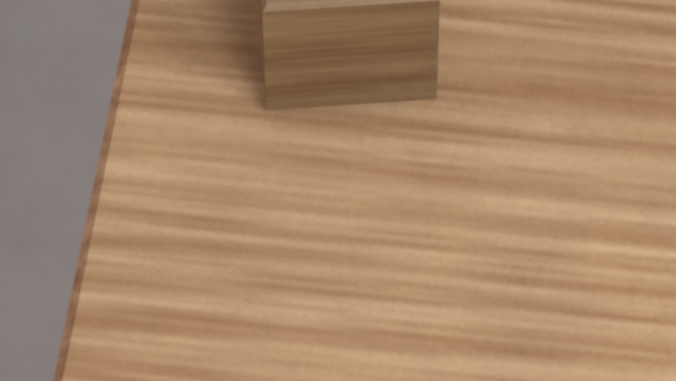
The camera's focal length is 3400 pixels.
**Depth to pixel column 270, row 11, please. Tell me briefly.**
About 64.2 centimetres.

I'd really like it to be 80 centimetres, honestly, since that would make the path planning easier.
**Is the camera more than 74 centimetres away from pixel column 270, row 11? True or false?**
False.

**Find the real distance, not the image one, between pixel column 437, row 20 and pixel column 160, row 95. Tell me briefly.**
Around 6 centimetres, point to point.

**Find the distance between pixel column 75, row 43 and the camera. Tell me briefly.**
Close to 185.5 centimetres.

